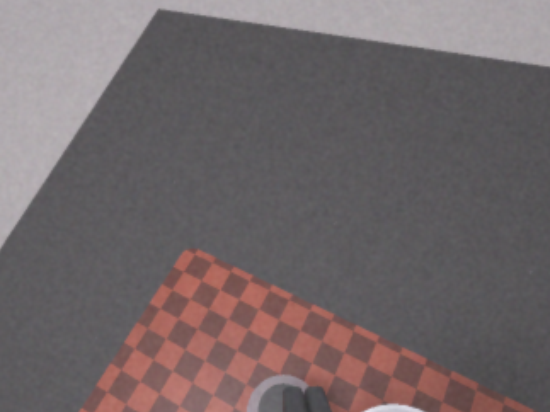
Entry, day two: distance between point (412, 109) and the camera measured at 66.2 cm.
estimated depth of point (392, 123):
64.9 cm.
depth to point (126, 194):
59.5 cm.
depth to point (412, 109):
66.2 cm.
